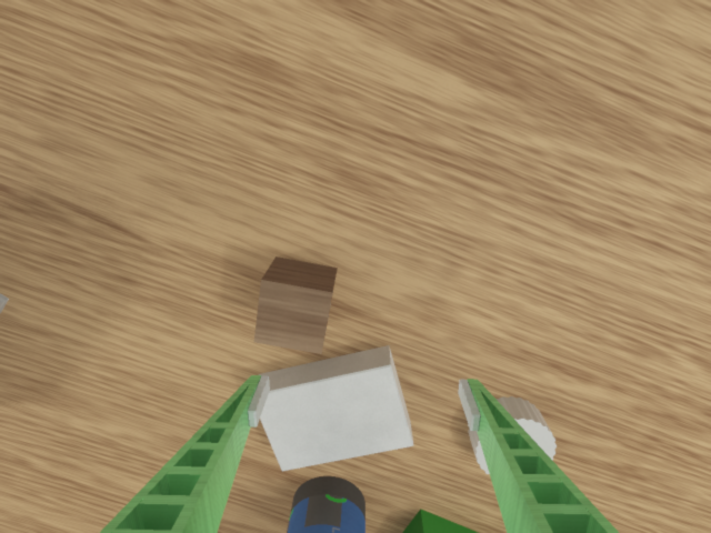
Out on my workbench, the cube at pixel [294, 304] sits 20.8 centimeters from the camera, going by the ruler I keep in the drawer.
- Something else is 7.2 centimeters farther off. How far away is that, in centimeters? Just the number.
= 28
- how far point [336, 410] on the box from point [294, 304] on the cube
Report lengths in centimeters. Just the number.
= 7.5
